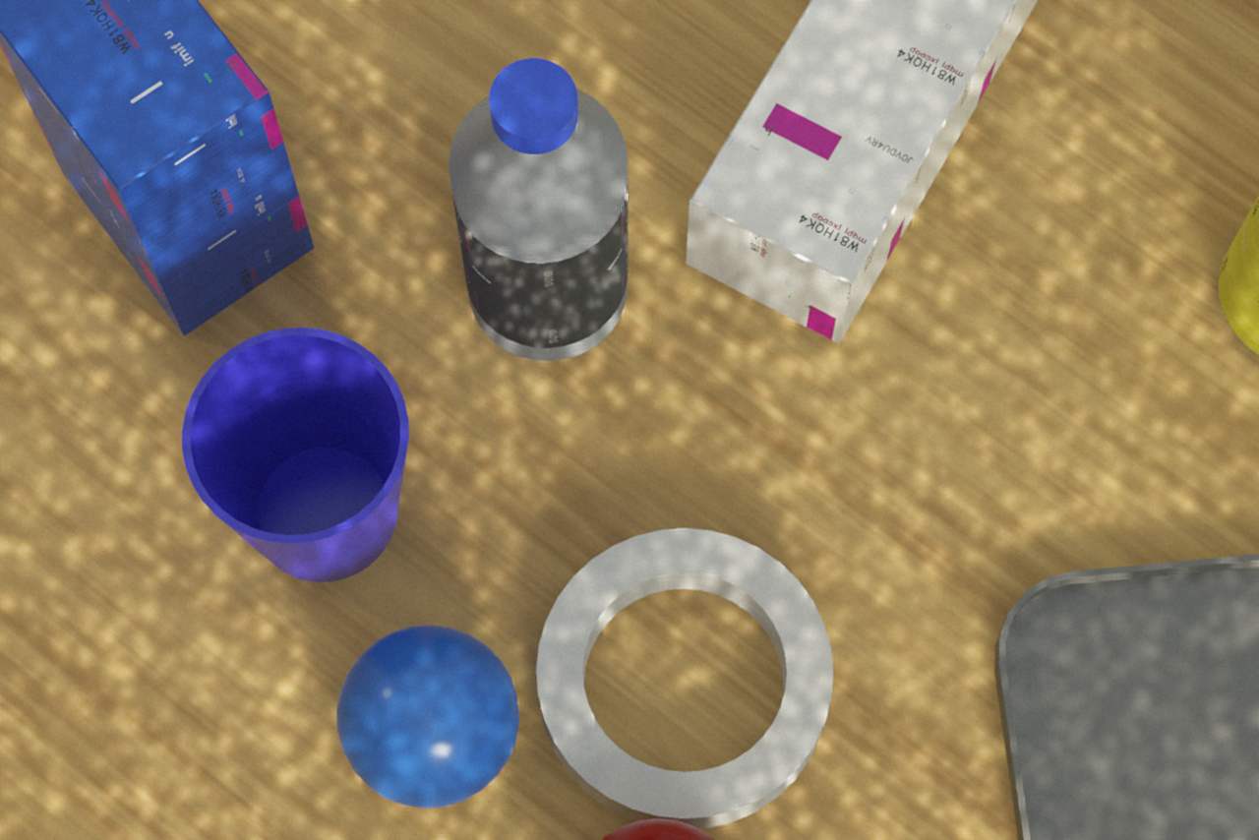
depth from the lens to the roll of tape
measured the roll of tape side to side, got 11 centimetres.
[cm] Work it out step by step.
Physical span = 11.0 cm (as stated)
Edge pixels: (537, 659), (830, 694)
Span in pixels = sqrt((830 - 537)^2 + (694 - 659)^2) = 295 px
Focal length: about 2720 px
Distance from the camera = focal length * physical span / span in pixels = 2720 * 11.0 / 295 = 101.4 cm
